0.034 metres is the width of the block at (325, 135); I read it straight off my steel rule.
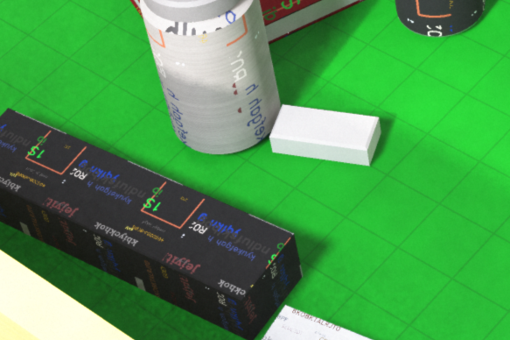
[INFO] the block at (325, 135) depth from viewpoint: 1.225 metres
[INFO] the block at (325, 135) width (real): 0.034 metres
